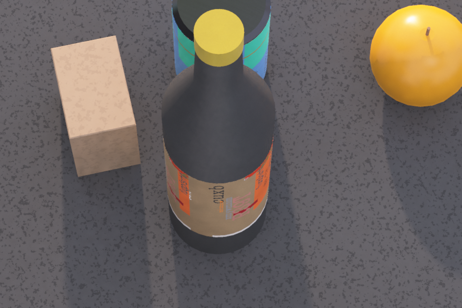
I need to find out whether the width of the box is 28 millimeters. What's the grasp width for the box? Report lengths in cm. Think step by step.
Depth: about 111.1 cm
Opposite edges: (64, 112), (129, 98)
Size in the image = sqrt((129 - 64)^2 + (112 - 98)^2) = 66 px
Focal length: about 1490 px
Physical size = depth * size in the image / focal length = 111.1 * 66 / 1490 = 4.9 cm
